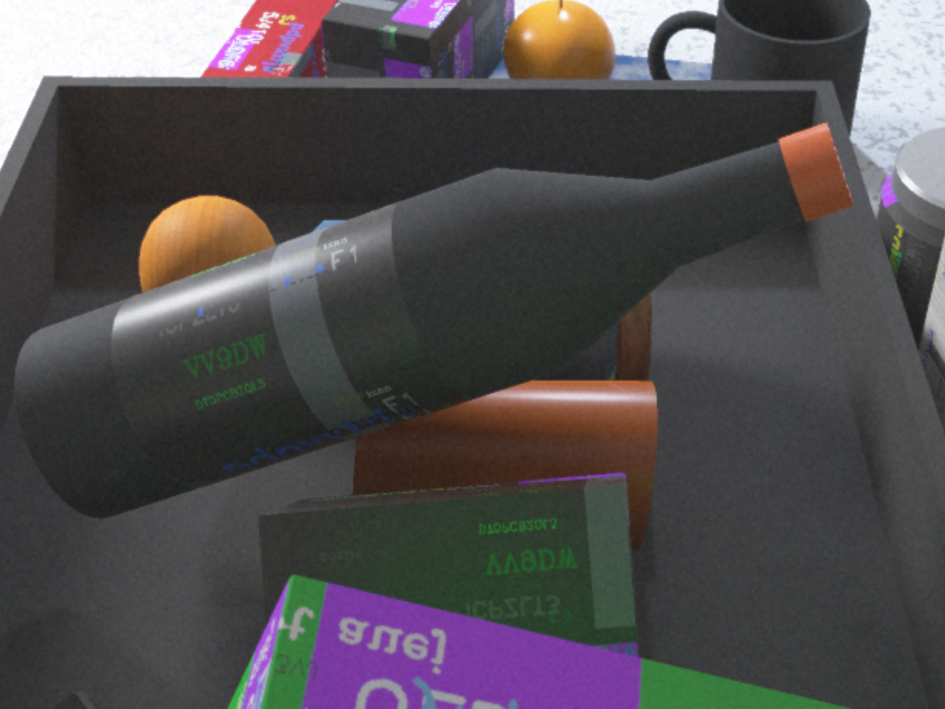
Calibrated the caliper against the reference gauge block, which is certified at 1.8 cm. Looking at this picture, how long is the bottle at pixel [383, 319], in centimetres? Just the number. 30.2
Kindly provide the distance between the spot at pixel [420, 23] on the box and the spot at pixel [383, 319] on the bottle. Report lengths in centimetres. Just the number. 33.8
